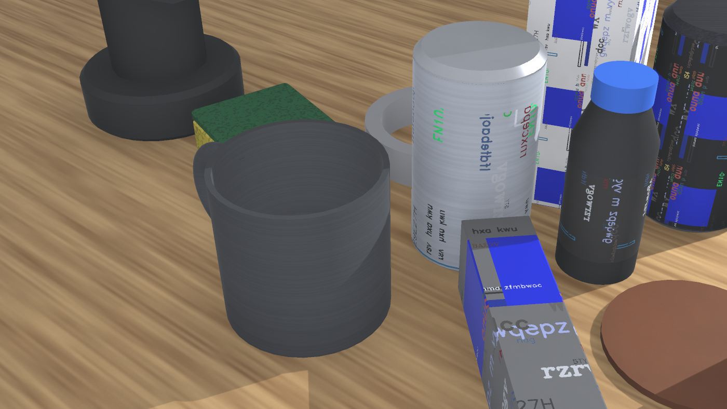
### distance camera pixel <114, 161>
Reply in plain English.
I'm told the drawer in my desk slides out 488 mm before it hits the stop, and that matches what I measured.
Approximately 566 mm.

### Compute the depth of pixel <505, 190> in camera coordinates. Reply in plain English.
It's about 428 mm away.

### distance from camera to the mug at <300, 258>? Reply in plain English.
Looks like 376 mm.

